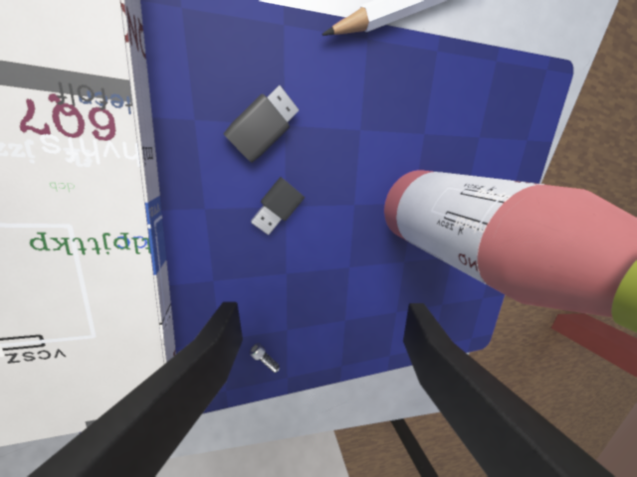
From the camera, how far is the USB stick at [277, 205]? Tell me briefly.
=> About 13.8 cm.
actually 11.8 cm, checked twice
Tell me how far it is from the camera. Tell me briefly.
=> That's given as 11.8 cm.
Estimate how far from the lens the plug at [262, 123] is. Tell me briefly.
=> The camera is 10.5 cm from the plug at [262, 123].
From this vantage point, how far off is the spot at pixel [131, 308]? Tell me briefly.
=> It's 10.6 cm away.
